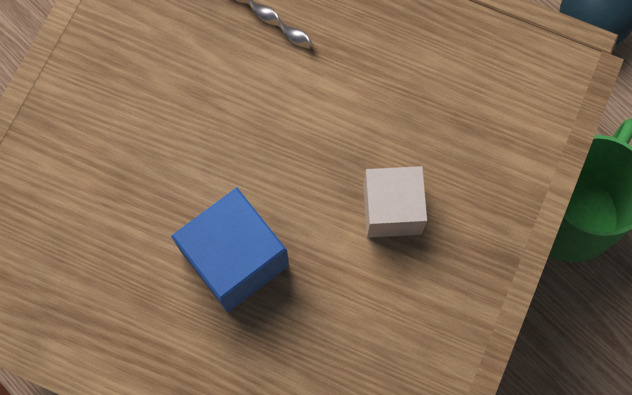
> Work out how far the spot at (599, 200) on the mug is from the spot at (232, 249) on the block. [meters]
approximately 0.45 m
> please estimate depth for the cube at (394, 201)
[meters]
approximately 0.51 m
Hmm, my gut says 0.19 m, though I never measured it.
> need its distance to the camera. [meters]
approximately 0.51 m
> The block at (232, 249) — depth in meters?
approximately 0.49 m
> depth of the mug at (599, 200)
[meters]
approximately 0.83 m
